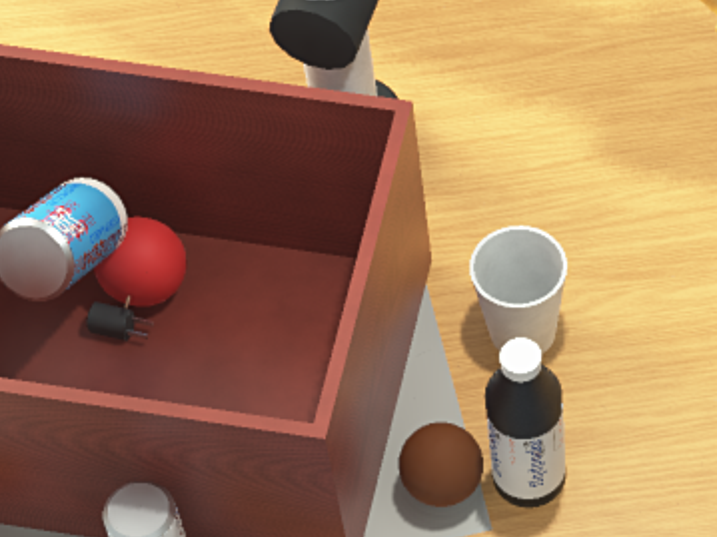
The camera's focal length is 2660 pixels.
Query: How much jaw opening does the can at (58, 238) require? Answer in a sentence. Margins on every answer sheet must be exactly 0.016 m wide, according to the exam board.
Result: The physical width of the can at (58, 238) comes out to 0.06 m.
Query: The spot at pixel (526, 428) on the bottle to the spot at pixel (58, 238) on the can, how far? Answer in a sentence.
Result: A string stretched from the spot at pixel (526, 428) on the bottle to the spot at pixel (58, 238) on the can would measure 0.38 m.
